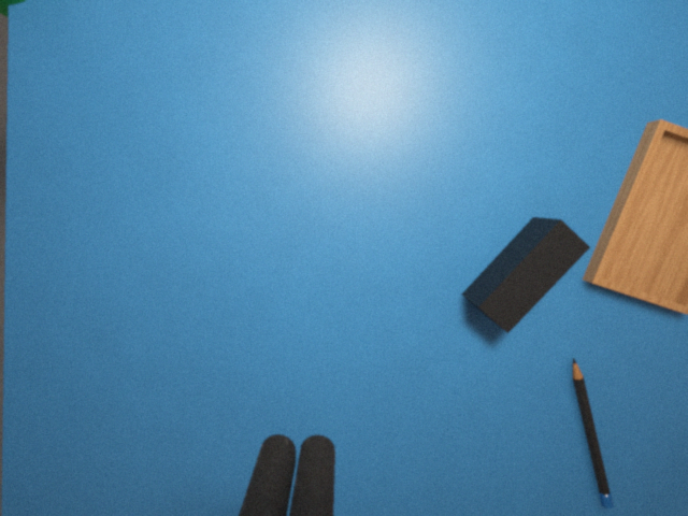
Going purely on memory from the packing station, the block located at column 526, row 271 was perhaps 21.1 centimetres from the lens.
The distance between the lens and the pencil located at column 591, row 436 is 32.5 centimetres.
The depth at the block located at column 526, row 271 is 27.4 centimetres.
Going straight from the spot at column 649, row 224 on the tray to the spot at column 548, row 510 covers 25.2 centimetres.
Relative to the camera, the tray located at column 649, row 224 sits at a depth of 30.7 centimetres.
